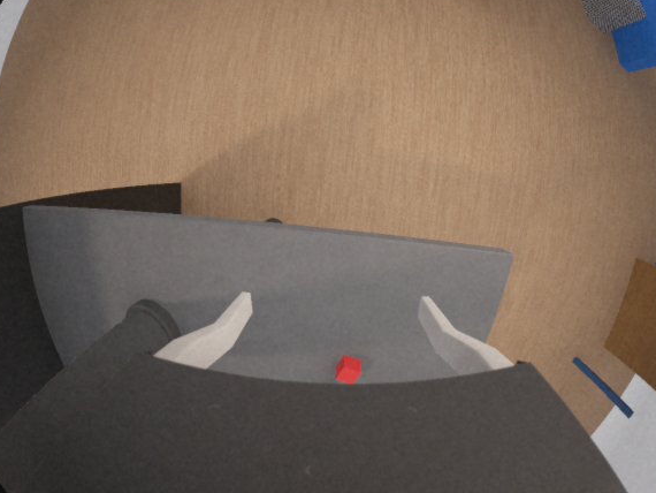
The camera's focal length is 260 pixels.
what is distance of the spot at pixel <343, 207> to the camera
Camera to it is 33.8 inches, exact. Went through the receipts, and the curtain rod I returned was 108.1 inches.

33.8 inches

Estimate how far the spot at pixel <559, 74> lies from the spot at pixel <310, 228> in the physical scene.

~56.1 inches

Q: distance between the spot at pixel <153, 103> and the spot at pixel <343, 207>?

~35.8 inches

